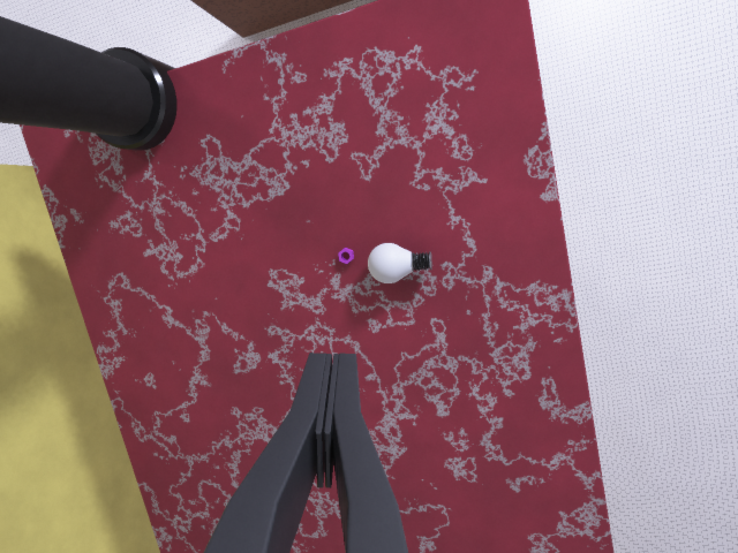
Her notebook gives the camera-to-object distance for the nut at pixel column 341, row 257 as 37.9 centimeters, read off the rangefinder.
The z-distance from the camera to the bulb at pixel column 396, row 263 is 34.4 centimeters.
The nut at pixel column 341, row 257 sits 37.9 centimeters from the camera.
